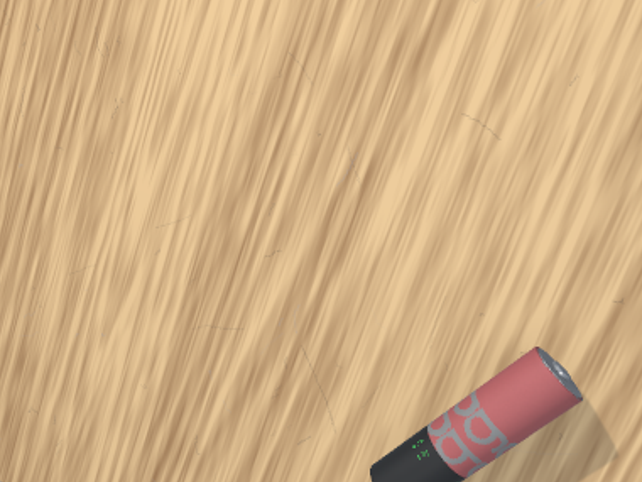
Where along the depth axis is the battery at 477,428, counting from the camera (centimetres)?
21 cm
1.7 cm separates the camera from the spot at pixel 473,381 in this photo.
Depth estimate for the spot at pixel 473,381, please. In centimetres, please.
It looks closer to 23 cm, so I'd double-check that 1.7 cm.
